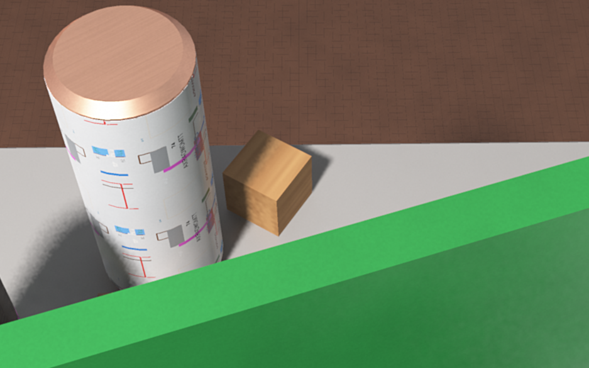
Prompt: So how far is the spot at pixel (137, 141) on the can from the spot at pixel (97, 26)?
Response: around 4.5 cm

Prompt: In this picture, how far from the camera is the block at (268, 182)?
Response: around 46.6 cm

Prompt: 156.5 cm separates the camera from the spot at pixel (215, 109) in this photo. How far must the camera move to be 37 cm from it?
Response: 119.5 cm

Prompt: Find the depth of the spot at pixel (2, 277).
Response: around 46 cm

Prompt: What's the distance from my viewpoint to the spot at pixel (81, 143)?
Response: around 36.4 cm

